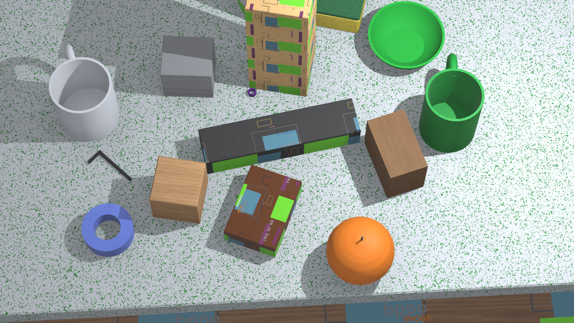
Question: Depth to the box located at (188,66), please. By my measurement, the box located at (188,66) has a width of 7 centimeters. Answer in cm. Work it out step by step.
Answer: Real span ≈ 7.0 cm (given)
Edge pixels: (160, 65), (215, 67)
Span in pixels = √((215 − 160)² + (67 − 65)²) = 55 px
Focal length ≈ 1370 px
Distance = focal length × real span / span in pixels = 1370 × 7.0 / 55 = 174.4 cm
